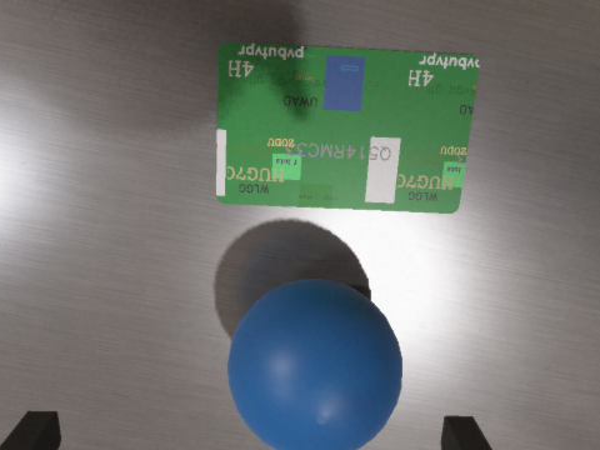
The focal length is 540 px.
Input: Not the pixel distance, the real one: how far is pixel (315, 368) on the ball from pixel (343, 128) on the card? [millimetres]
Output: Approximately 81 millimetres.
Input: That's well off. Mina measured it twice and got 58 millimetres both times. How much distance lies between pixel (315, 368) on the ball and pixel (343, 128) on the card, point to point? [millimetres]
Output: 58 millimetres, going by the figure you gave.
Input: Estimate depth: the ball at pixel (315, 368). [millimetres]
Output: It's 108 millimetres away.
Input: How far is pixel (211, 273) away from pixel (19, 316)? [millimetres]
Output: Straight line: 53 millimetres.
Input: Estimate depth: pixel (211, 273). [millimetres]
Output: 142 millimetres from the camera.
